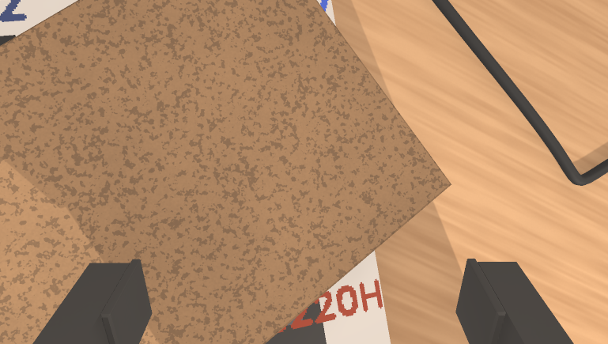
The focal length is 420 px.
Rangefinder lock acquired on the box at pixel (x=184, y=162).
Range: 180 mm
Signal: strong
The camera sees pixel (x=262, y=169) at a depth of 186 mm.
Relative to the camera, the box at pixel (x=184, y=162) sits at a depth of 180 mm.
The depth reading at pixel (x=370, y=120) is 196 mm.
